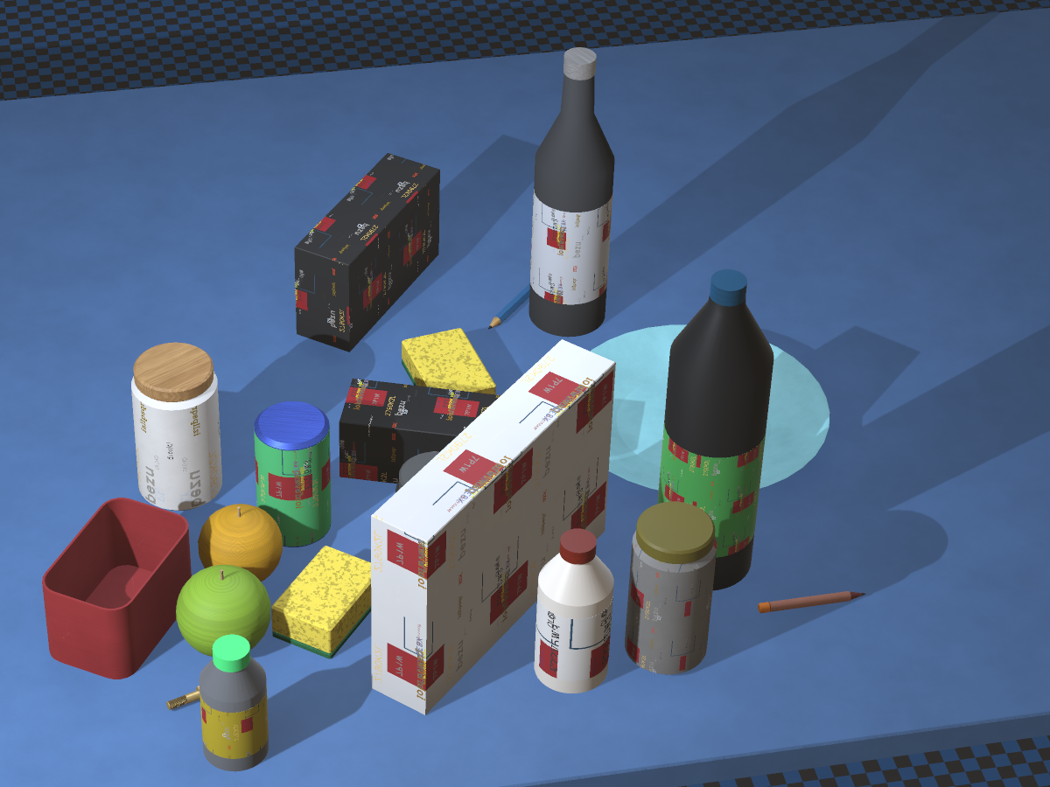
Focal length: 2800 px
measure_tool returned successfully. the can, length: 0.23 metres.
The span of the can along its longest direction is 0.23 metres.
